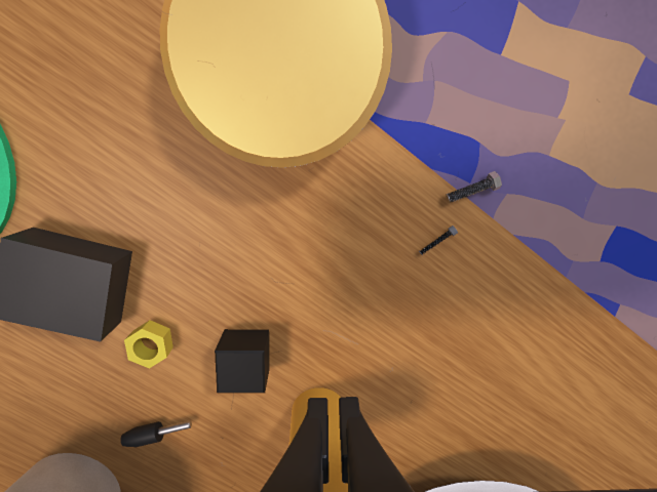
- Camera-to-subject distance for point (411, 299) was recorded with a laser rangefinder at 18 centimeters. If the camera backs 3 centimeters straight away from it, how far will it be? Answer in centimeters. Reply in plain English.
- That comes to 21 centimeters.
